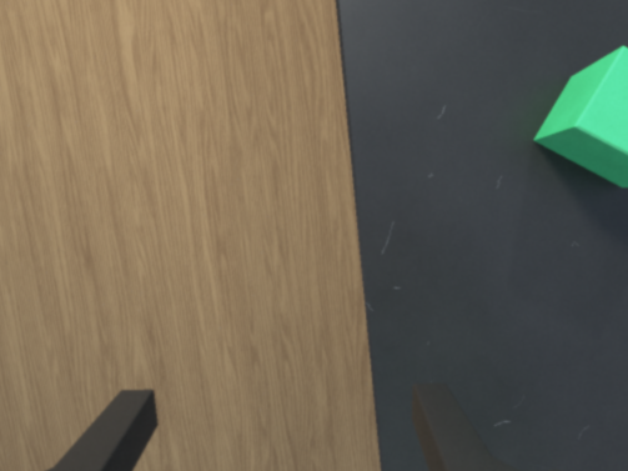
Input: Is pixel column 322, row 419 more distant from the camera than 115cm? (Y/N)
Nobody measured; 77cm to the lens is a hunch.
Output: N.
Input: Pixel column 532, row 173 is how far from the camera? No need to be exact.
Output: Pixel column 532, row 173 sits 24cm from the camera.
